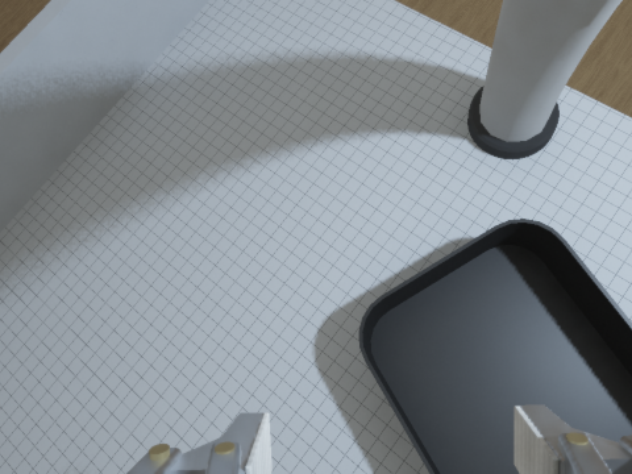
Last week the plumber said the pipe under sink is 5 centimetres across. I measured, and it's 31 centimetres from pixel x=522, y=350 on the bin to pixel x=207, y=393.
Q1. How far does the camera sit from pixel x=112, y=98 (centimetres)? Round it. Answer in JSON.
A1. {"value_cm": 63}

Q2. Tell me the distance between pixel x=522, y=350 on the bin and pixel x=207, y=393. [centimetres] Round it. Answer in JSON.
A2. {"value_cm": 31}

